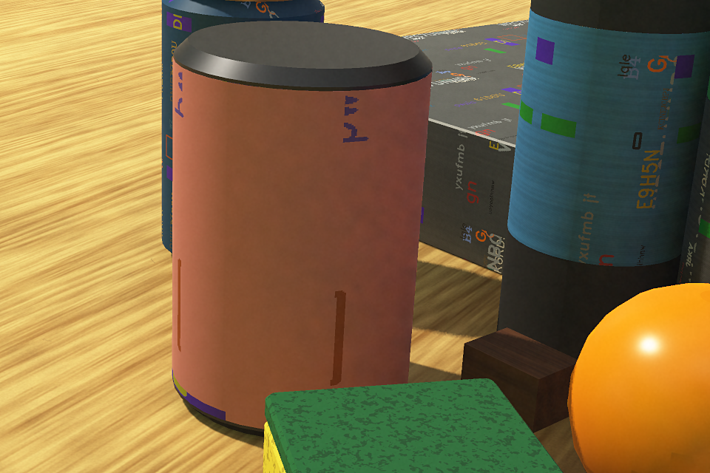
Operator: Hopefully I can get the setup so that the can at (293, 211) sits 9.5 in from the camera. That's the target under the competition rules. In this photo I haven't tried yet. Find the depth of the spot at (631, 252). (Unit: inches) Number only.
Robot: 15.3
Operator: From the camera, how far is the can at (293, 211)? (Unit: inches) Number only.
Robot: 12.8
